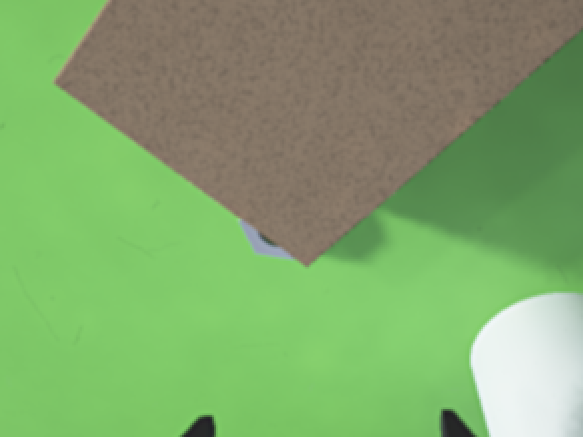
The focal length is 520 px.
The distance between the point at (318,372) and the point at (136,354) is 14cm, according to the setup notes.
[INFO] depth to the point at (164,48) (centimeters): 20
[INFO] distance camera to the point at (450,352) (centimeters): 39
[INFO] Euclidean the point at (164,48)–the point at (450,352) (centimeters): 30
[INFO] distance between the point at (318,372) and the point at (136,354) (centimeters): 14
